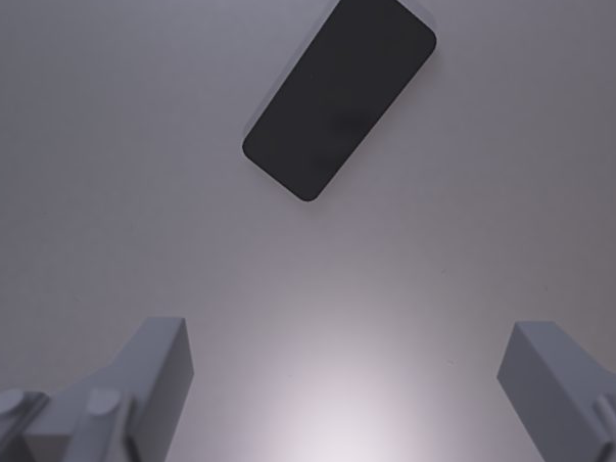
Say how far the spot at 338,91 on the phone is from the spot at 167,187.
16.3 centimeters
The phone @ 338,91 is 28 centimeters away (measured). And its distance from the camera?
28 centimeters
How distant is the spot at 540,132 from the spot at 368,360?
23.1 centimeters
